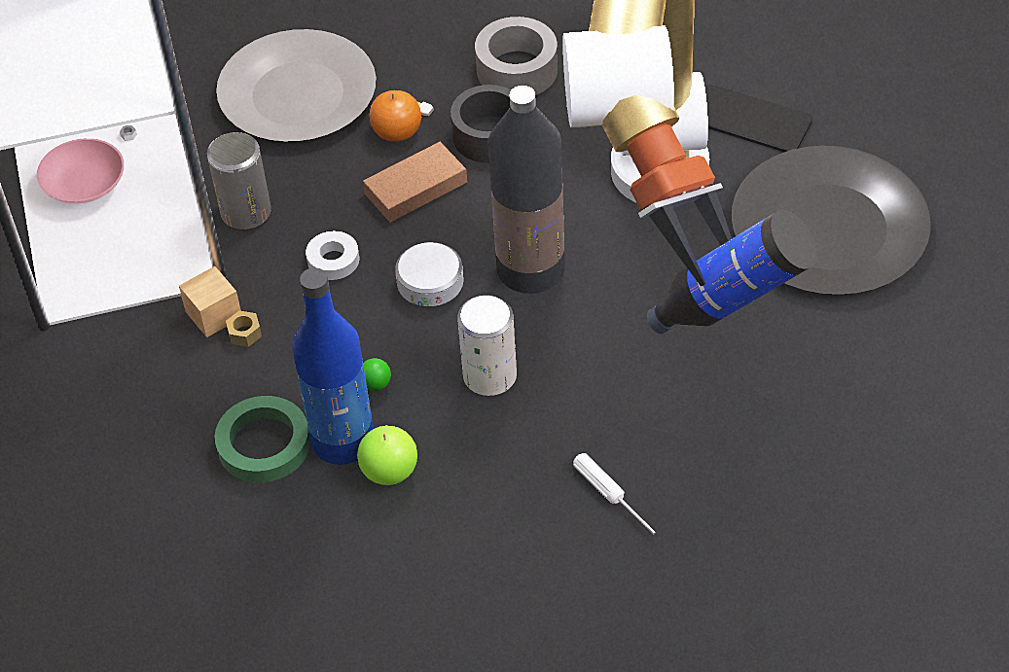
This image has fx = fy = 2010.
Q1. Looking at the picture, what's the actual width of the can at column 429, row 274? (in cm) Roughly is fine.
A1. 8 centimetres

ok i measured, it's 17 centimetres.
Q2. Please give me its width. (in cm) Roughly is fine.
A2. 17 centimetres

